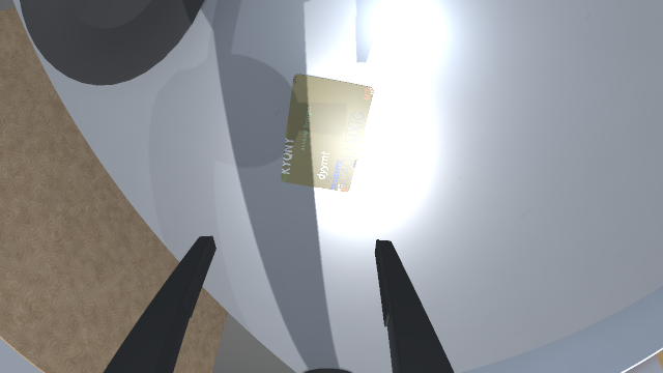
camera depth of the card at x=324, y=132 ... 22.5 centimetres
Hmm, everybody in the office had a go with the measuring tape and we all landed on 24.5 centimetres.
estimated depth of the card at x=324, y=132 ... 24.5 centimetres
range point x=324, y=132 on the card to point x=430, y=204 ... 11.6 centimetres
